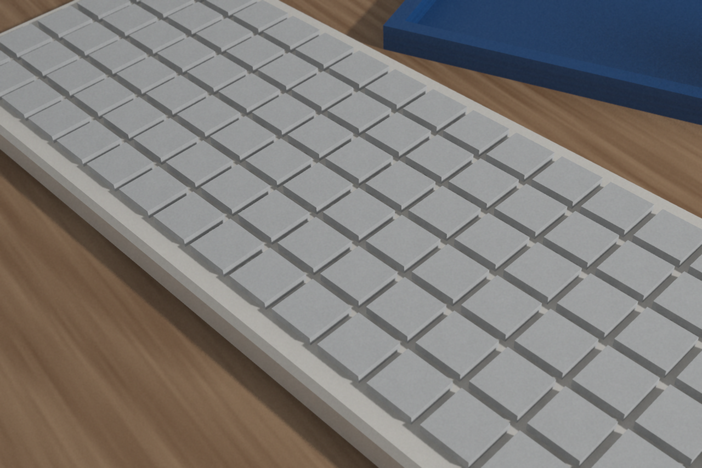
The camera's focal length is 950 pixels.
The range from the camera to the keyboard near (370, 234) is 0.294 m.
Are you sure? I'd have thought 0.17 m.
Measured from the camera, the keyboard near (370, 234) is 0.294 m away.
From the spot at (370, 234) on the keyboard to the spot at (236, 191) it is 0.047 m.
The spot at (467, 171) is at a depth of 0.31 m.
